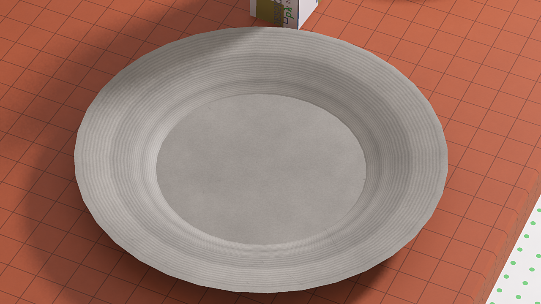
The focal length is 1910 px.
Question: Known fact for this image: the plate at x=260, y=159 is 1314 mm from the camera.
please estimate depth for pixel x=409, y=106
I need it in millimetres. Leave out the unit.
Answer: 1334

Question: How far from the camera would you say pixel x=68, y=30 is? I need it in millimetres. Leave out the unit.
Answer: 1414

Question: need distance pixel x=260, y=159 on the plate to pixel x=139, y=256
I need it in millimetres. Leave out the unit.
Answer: 130

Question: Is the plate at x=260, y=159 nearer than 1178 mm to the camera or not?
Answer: No

